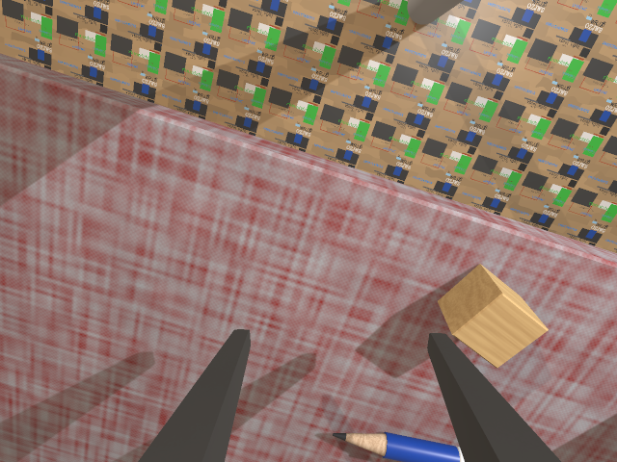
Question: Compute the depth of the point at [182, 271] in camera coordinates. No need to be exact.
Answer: 22 centimetres

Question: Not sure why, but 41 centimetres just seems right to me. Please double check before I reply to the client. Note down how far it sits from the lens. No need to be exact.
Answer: 22 centimetres

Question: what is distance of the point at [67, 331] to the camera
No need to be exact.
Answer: 25 centimetres

